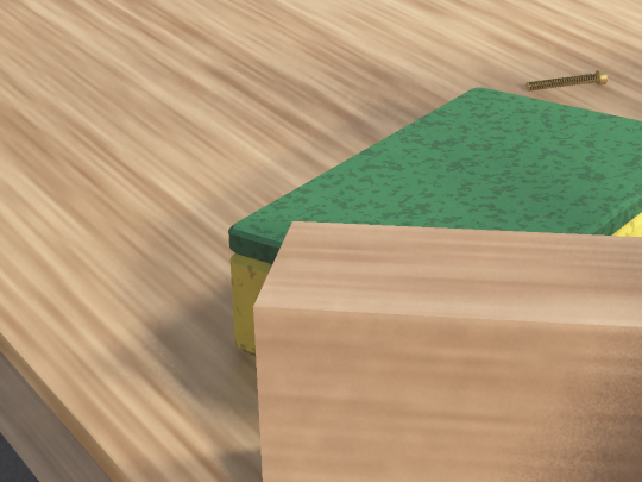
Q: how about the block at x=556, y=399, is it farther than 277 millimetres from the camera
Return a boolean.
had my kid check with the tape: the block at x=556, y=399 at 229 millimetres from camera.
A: False.
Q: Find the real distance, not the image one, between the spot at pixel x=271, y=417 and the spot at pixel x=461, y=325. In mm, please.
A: It comes to 30 millimetres.
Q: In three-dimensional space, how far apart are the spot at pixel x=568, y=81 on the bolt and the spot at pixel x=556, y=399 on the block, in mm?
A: It comes to 185 millimetres.
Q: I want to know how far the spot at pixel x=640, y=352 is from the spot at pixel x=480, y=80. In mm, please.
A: It comes to 194 millimetres.
